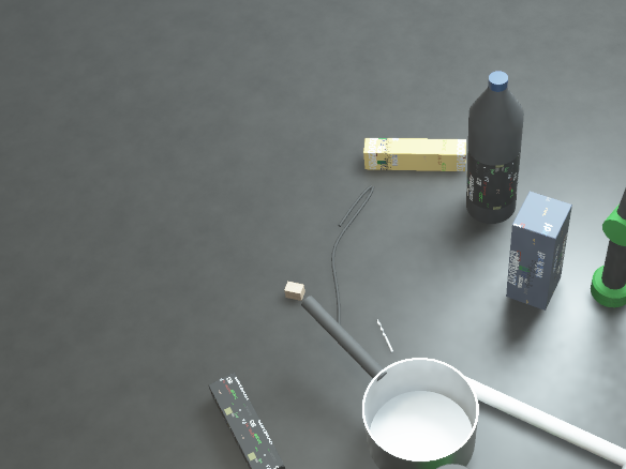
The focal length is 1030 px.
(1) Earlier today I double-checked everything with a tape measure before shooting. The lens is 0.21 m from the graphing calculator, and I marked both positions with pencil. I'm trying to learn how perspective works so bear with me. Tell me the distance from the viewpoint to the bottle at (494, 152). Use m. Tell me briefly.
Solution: I'd estimate 1.67 m.
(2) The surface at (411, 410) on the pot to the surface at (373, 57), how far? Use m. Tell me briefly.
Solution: My estimate is 0.82 m.
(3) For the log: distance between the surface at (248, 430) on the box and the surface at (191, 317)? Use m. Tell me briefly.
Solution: About 0.27 m apart.
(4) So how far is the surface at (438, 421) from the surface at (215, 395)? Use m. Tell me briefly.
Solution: That's roughly 0.35 m.
